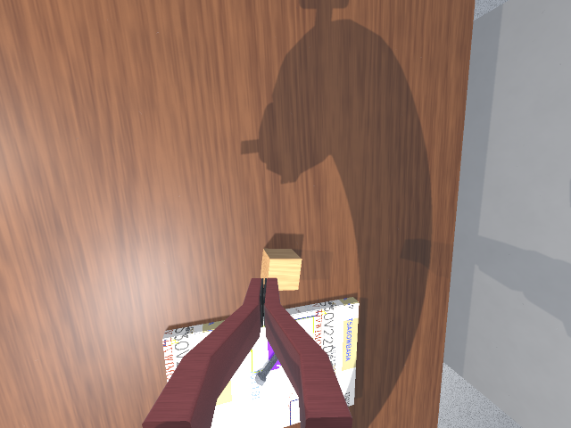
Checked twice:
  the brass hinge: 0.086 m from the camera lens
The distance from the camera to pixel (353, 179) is 0.31 m.
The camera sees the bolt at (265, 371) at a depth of 0.29 m.
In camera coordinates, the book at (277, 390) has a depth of 0.31 m.
